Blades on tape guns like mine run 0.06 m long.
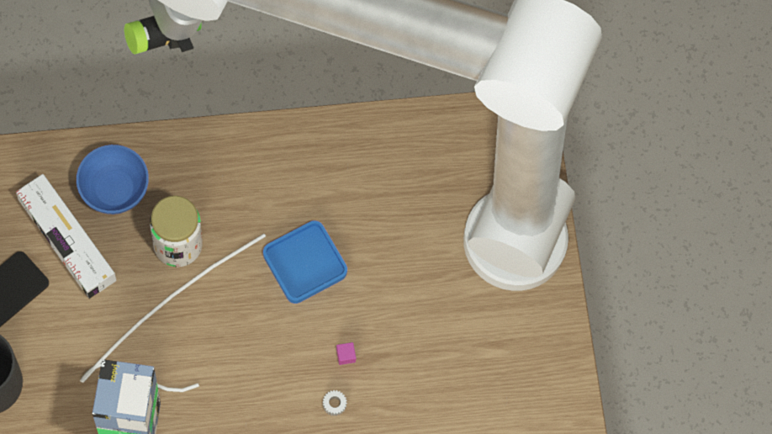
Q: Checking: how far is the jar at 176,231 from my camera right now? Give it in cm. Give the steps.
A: Physical size ≈ 6.7 cm
Endpoints: (151, 234), (200, 227)
Size in the image = sqrt((200 - 151)^2 + (234 - 227)^2) = 49 px
Focal length ≈ 2200 px
Depth = focal length * physical size / size in the image = 2200 * 6.7 / 49 = 300.8 cm
